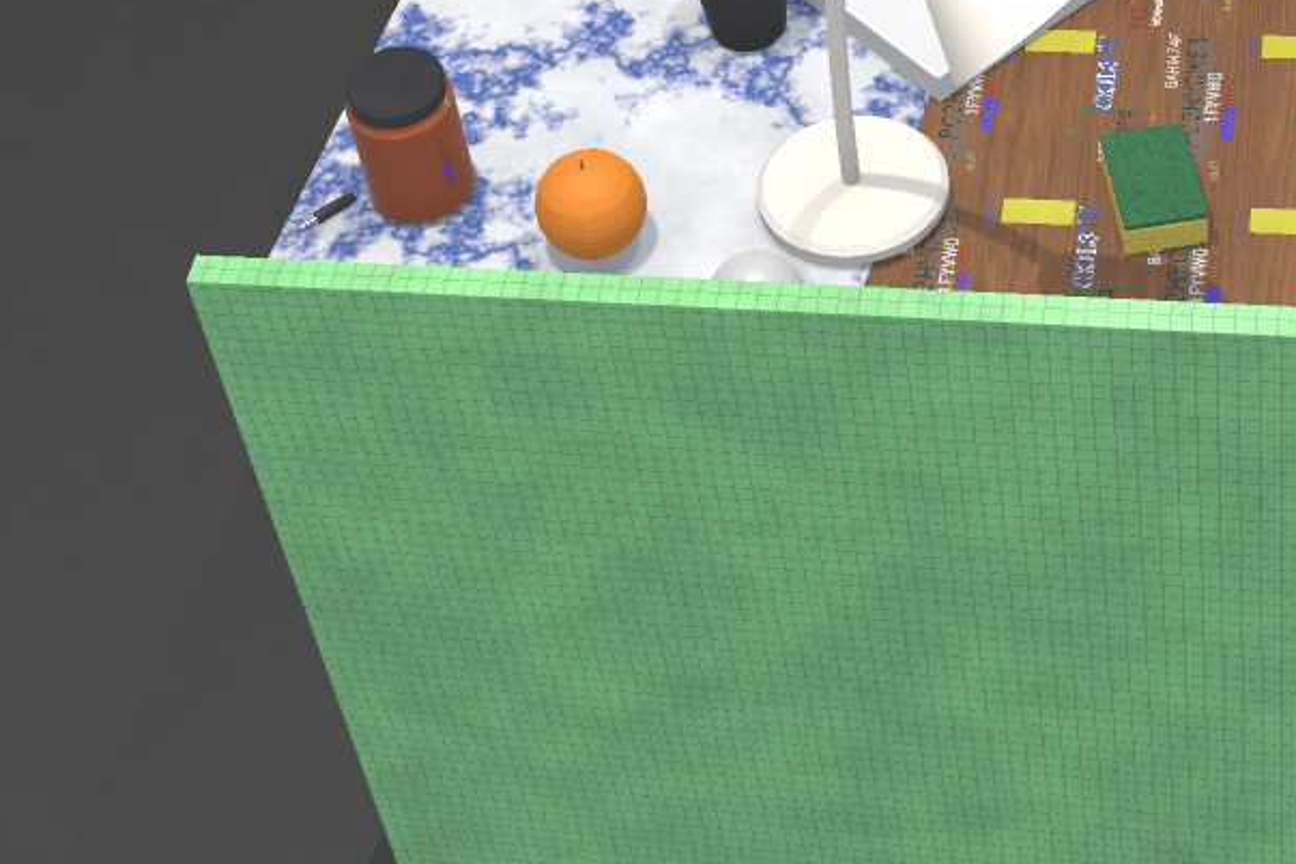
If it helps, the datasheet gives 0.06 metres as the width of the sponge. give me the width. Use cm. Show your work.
True size = 6.0 cm (from the question)
There's nothing to calculate: the width is 6.0 cm.
